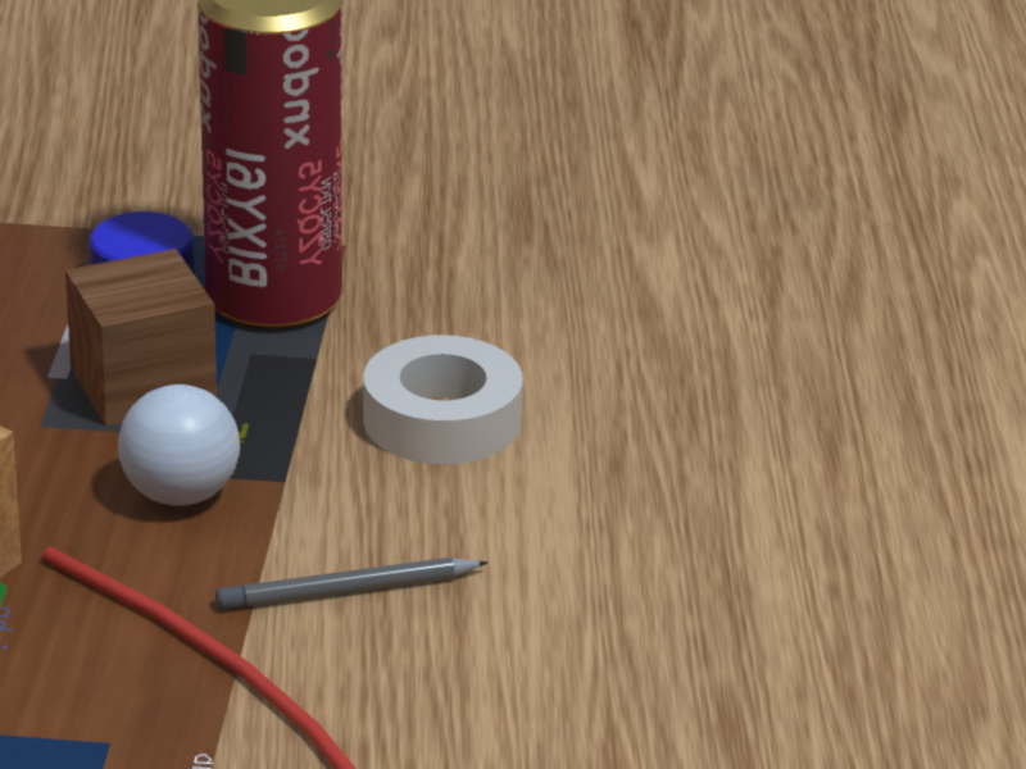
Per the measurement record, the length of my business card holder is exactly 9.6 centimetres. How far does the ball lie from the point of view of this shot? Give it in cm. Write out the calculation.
Physical size ≈ 4.2 cm
Edges: (136, 402), (221, 487)
Apparent size = √((221 − 136)² + (487 − 402)²) = 120 px
Focal length ≈ 3440 px
Depth = focal length × physical size ÷ apparent size = 3440 × 4.2 ÷ 120 = 120.4 cm
